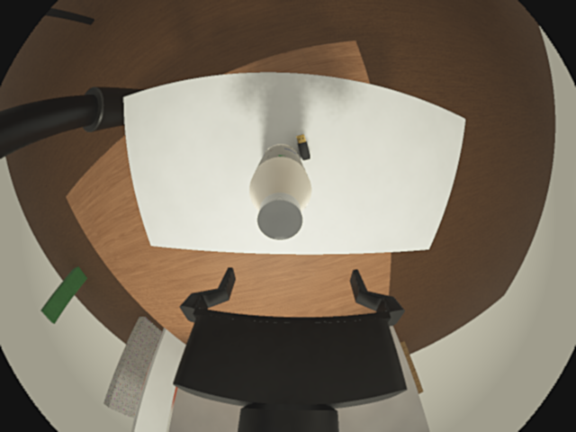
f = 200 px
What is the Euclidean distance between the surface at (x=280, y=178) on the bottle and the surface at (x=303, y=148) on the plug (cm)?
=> 13.9
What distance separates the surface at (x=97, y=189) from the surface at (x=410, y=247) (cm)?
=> 70.9
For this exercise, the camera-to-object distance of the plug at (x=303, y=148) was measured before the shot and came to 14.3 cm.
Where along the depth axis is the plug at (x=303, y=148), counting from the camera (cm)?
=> 14.3
